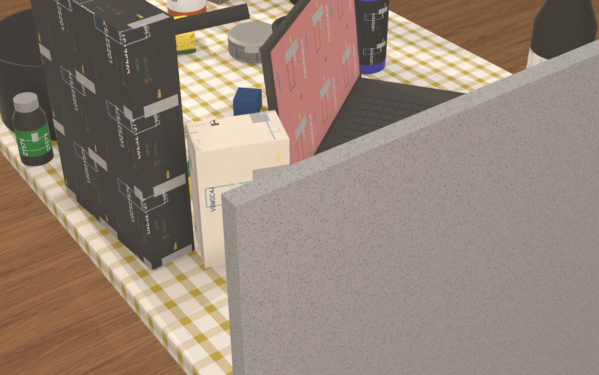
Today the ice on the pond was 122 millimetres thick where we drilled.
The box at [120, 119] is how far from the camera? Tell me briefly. The box at [120, 119] sits about 919 millimetres away.
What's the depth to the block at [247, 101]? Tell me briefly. It's about 1263 millimetres away.
